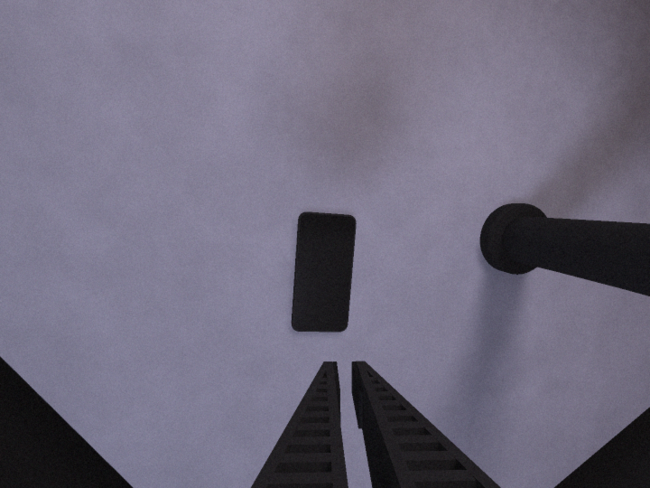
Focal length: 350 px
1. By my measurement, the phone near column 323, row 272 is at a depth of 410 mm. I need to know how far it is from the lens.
410 mm
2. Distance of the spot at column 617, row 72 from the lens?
454 mm
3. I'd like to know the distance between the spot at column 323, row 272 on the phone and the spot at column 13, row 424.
541 mm
